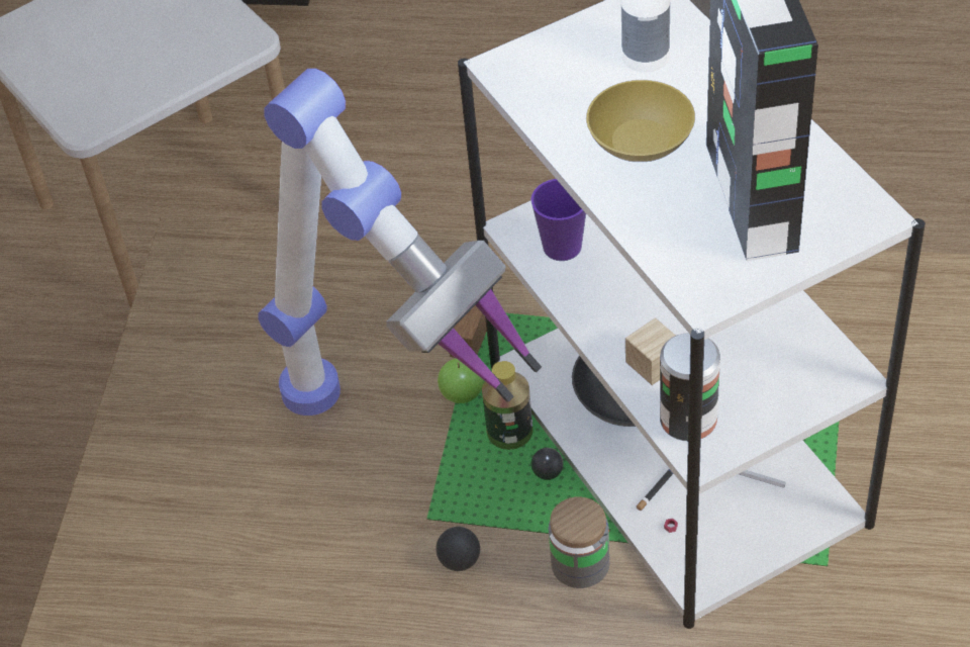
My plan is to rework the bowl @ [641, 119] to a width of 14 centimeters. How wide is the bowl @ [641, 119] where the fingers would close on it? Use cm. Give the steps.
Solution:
Depth ≈ 198.1 cm
Opposite edges: (586, 121), (694, 121)
Apparent span = 694 − 586 = 108 px
Focal length ≈ 1820 px
Physical span = depth × apparent span ÷ focal length = 198.1 × 108 ÷ 1820 = 11.8 cm
